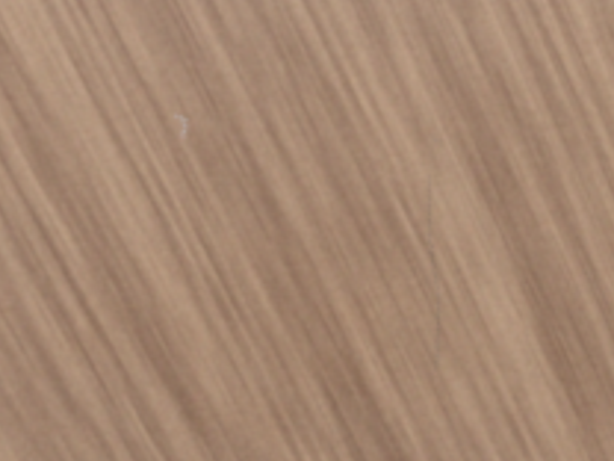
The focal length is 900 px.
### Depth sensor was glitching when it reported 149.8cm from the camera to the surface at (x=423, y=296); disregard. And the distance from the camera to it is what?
18.7cm.

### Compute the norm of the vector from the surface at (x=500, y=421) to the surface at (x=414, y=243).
4.3cm.

